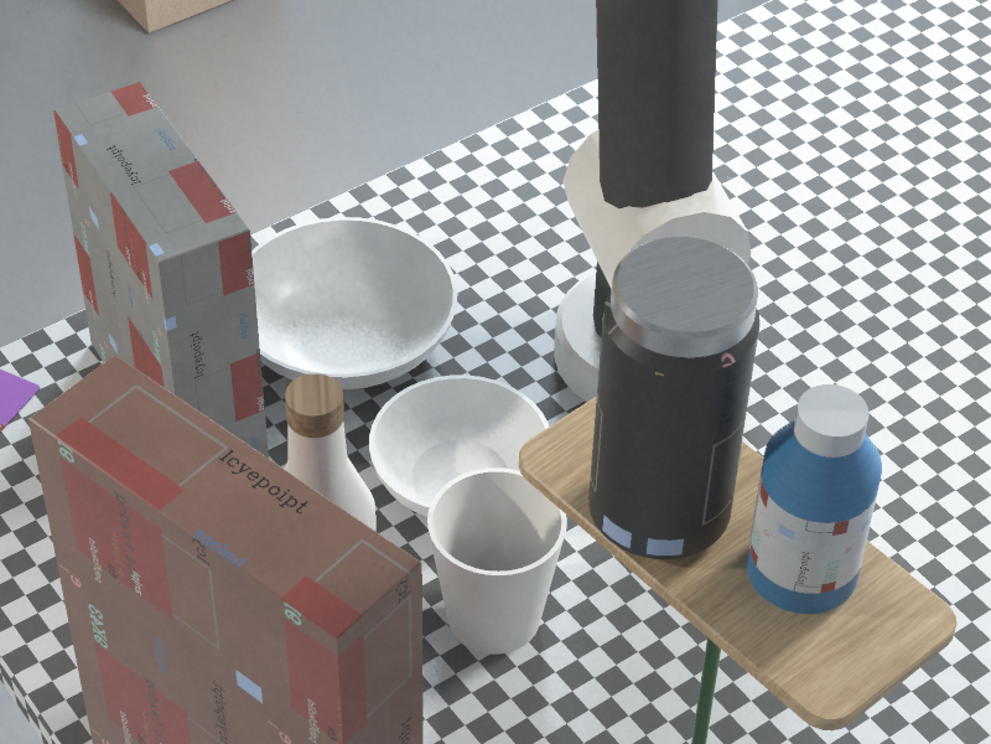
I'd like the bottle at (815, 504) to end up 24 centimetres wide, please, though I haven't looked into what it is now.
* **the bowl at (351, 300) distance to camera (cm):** 150.2
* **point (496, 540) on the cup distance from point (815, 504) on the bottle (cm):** 41.6
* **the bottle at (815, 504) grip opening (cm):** 5
